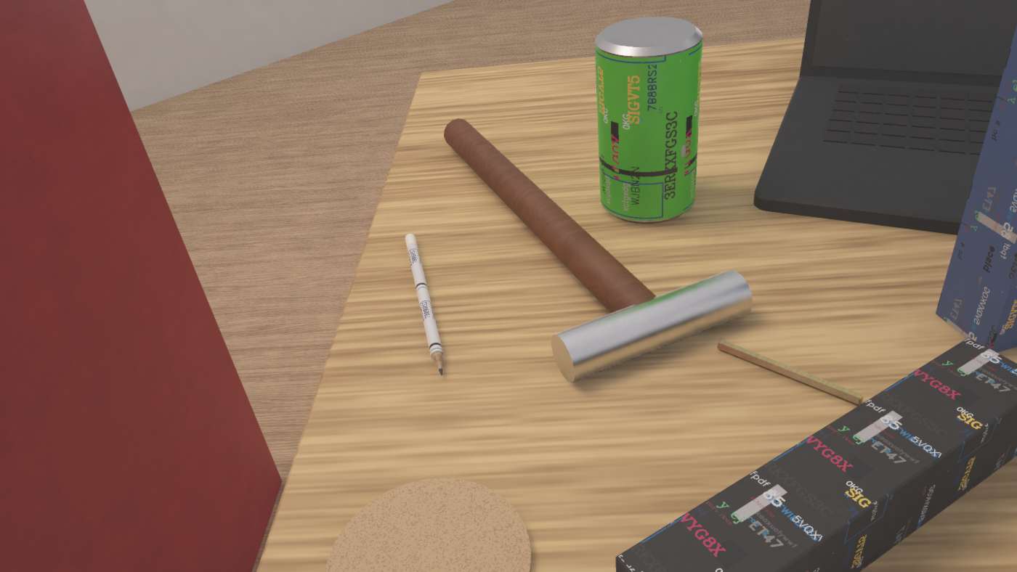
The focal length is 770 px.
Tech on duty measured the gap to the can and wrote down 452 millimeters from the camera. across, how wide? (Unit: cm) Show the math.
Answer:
Distance from the camera = 45.2 cm (from the question)
Endpoints: (598, 120), (698, 120)
Apparent span = 698 - 598 = 100 px
Physical span = distance from the camera · apparent span / focal length = 45.2 · 100 / 770 = 5.9 cm
